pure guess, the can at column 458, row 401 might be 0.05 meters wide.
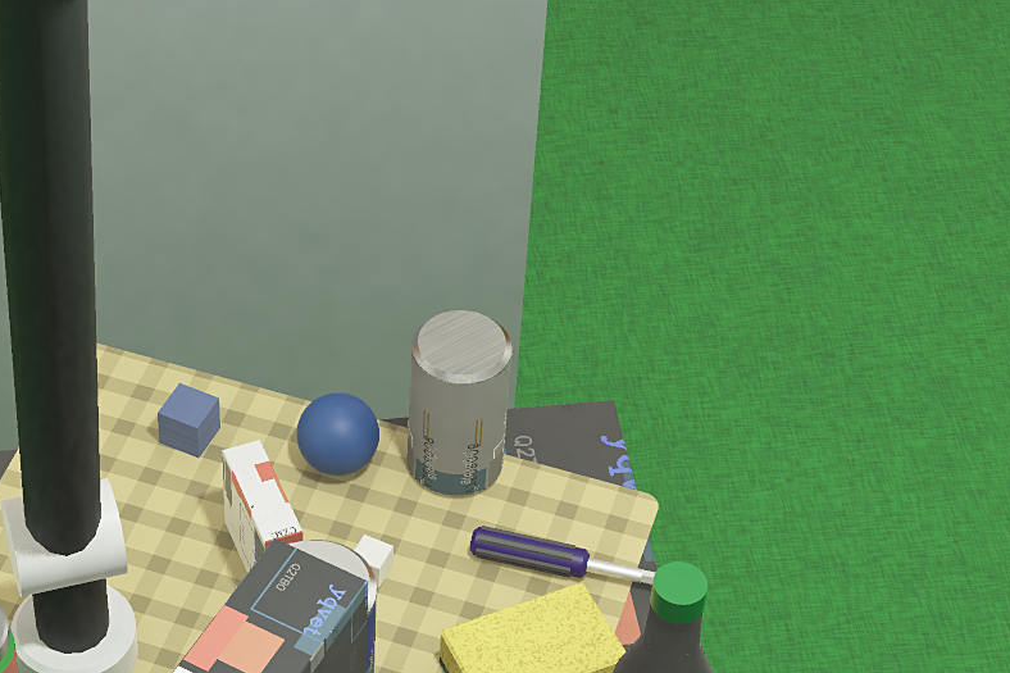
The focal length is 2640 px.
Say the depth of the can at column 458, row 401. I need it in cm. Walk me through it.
True span ≈ 6.4 cm
Edges: (409, 401), (506, 405)
Span in pixels = sqrt((506 - 409)^2 + (405 - 401)^2) = 97 px
Distance from the camera = focal length * true span / span in pixels = 2640 * 6.4 / 97 = 174.2 cm
